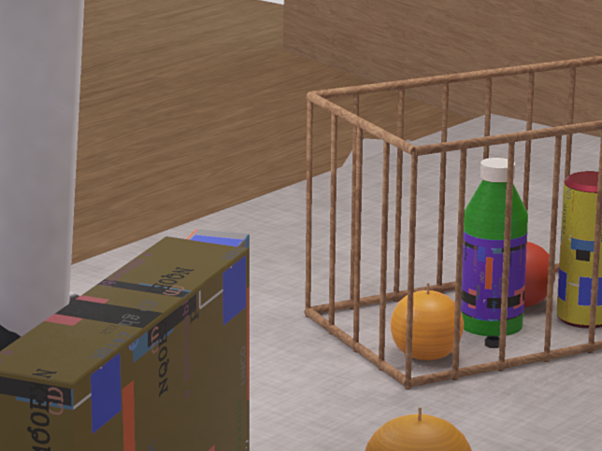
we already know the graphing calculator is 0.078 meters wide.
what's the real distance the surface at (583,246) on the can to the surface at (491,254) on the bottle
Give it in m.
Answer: 0.086 meters
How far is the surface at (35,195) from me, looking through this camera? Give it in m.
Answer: Looks like 1.295 meters.
